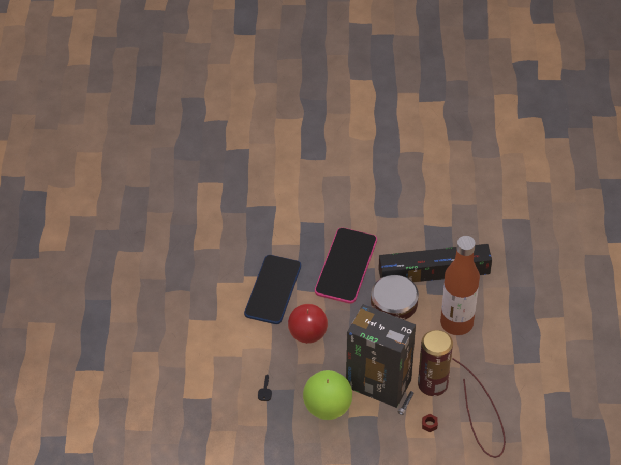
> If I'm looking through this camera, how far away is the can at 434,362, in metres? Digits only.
2.67
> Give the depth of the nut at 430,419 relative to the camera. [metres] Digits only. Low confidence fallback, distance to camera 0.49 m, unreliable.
2.72
